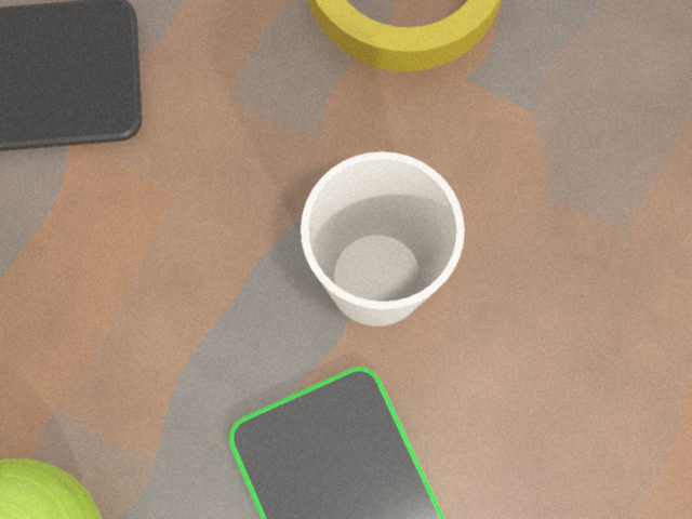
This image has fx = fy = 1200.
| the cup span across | 67 mm |
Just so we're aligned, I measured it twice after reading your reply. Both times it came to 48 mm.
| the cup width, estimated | 48 mm |
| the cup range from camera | 413 mm |
